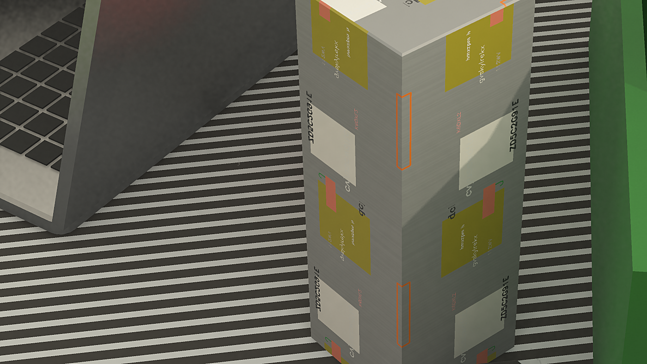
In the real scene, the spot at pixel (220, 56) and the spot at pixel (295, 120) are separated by 68 millimetres, point to point.
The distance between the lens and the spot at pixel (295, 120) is 928 millimetres.
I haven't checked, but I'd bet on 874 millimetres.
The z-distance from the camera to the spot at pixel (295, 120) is 928 millimetres.
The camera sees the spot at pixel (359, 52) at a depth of 645 millimetres.
